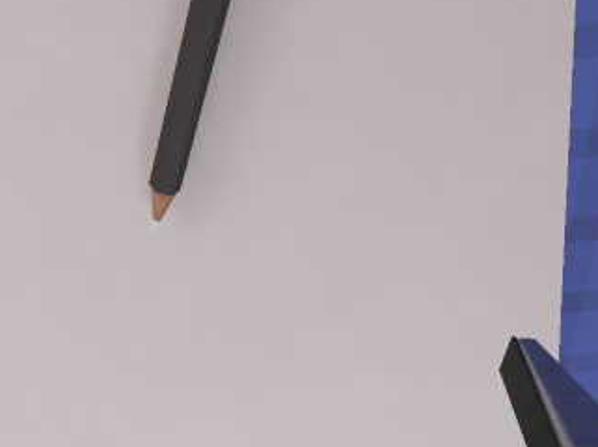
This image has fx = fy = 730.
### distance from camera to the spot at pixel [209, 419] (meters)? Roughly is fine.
Looks like 0.32 metres.

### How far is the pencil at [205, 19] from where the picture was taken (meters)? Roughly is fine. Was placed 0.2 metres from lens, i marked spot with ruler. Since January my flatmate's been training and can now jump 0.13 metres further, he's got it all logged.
It's 0.2 metres.

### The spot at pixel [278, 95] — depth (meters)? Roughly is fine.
The camera is 0.23 metres from the spot at pixel [278, 95].

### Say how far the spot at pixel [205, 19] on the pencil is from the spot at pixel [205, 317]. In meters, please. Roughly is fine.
I get 0.12 metres.

